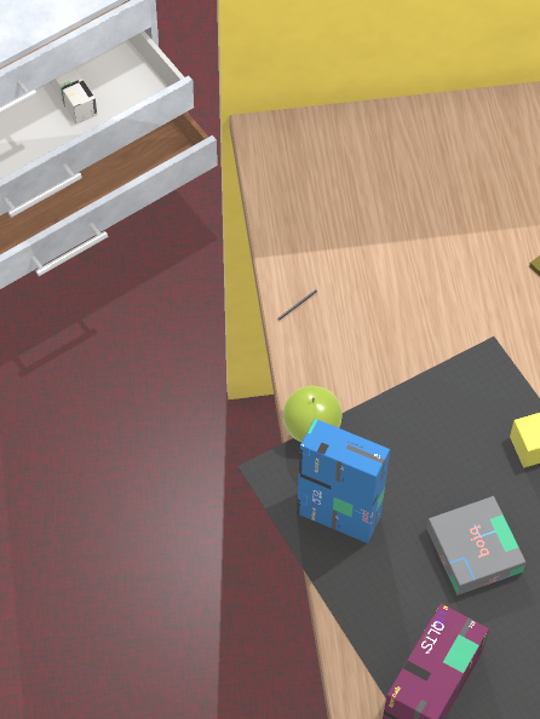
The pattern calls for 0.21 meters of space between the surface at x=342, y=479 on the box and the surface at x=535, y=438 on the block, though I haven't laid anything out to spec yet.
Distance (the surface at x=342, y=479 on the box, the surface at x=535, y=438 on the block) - 0.27 meters
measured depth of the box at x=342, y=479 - 2.02 meters
